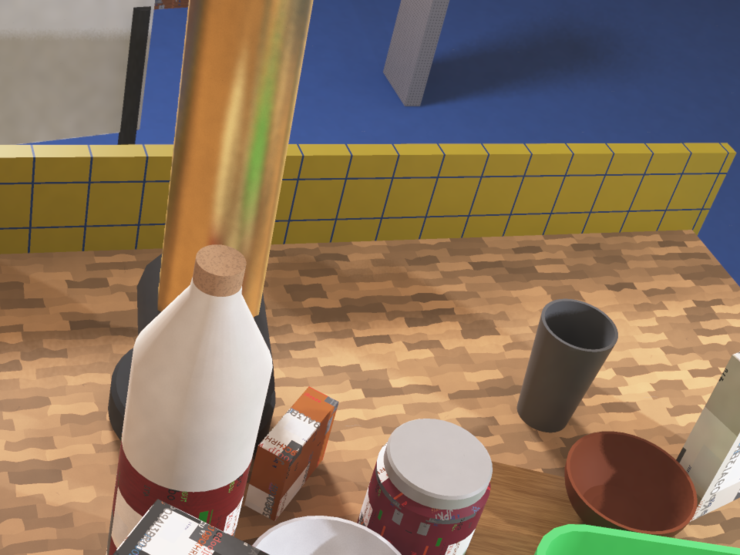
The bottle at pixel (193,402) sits 29.1 in from the camera.
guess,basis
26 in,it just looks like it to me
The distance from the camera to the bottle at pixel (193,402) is 29.1 in.
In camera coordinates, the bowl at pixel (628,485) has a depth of 42.9 in.
